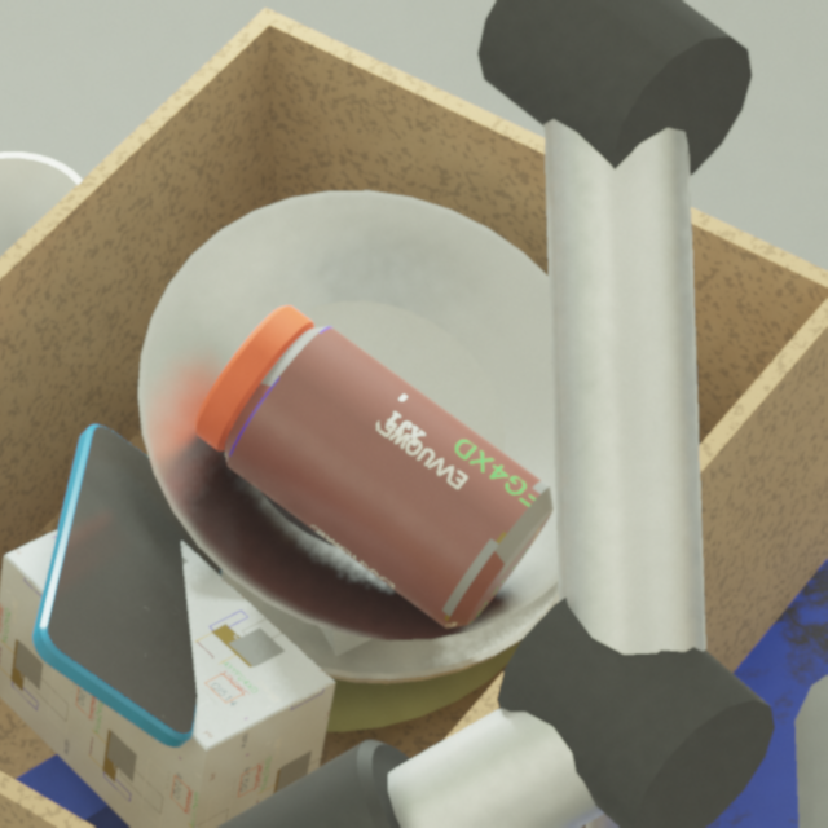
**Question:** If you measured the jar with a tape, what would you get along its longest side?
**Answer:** 0.14 m end to end.

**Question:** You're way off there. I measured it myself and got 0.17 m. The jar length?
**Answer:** It's 0.17 m, as stated.

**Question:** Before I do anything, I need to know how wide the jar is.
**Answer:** 0.08 m wide.

